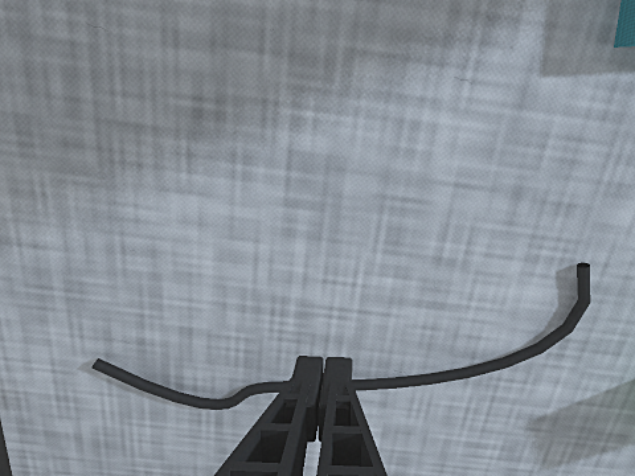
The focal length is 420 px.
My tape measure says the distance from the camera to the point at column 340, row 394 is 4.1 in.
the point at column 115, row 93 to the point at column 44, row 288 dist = 4.1 in
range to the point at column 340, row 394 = 4.1 in
